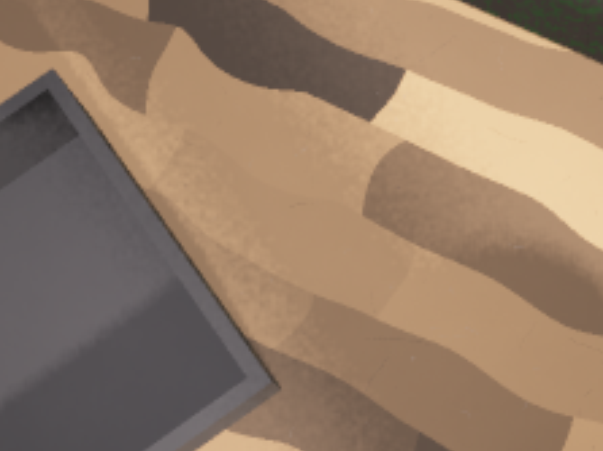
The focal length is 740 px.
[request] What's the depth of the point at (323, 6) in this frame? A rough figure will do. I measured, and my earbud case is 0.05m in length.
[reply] ~0.31m
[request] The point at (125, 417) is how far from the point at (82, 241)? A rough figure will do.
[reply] ~0.07m
